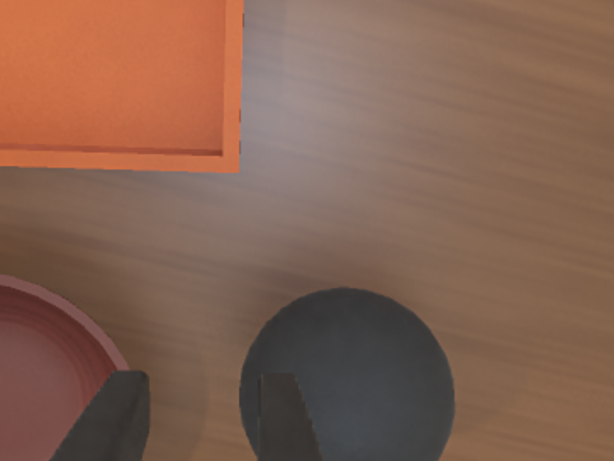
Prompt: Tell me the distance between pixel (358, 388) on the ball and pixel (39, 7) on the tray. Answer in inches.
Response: 5 in

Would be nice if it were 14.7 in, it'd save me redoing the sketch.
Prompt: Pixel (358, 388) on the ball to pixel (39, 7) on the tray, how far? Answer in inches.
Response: 5 in

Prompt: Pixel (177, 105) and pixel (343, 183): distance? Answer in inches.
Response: 2.1 in

